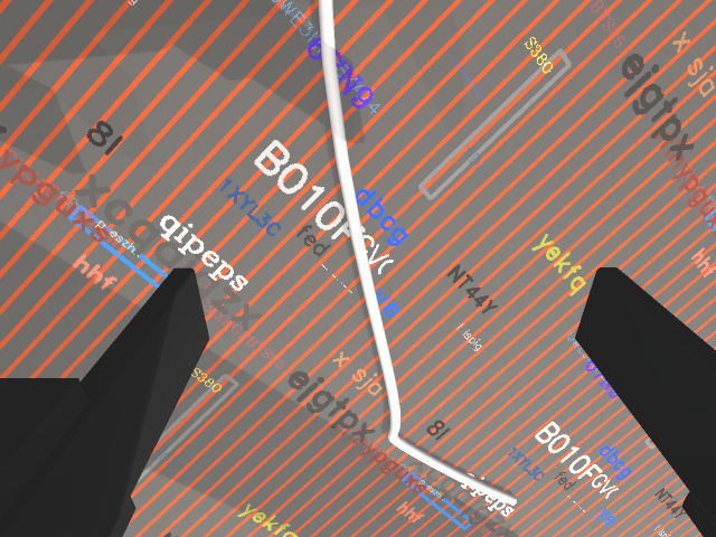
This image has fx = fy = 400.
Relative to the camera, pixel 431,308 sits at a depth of 0.179 m.
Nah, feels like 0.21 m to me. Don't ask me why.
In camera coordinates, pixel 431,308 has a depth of 0.179 m.
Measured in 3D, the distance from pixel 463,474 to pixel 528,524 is 0.06 m.
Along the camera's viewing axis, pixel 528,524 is 0.224 m out.
